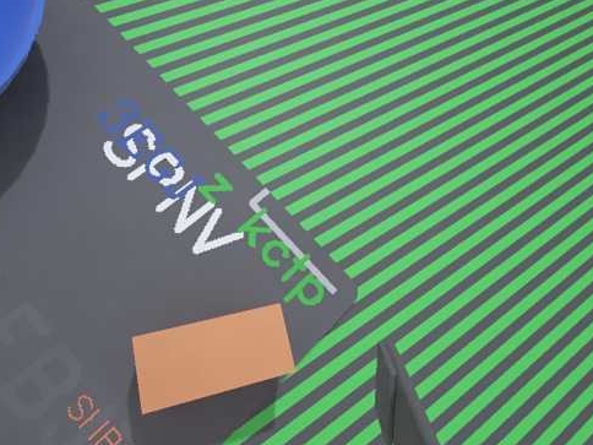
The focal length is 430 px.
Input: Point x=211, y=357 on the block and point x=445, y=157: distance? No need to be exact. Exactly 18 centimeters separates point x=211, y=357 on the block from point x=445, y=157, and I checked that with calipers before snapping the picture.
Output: 18 centimeters.
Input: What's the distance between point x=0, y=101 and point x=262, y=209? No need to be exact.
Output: ~14 centimeters.
